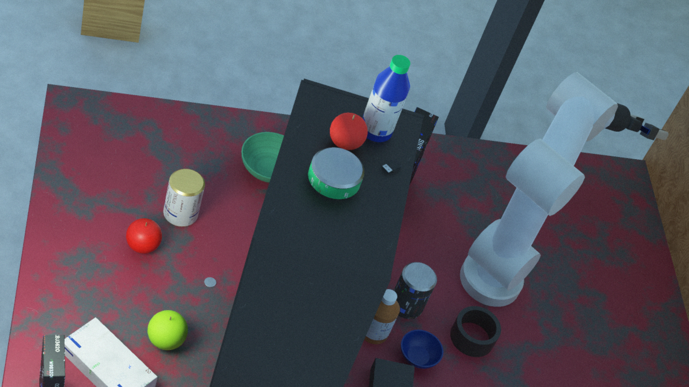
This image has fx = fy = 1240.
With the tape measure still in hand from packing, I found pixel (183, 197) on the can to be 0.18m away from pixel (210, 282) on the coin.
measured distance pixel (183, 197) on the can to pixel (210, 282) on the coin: 0.18m
